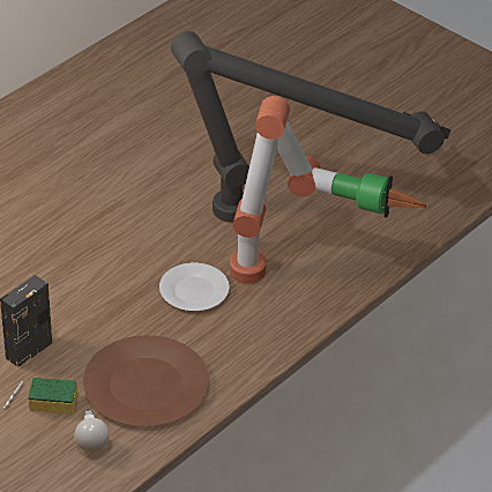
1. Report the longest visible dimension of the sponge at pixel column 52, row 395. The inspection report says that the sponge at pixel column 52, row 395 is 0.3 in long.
That 0.3 in doesn't fit this picture. I'd estimate 0.3 feet.
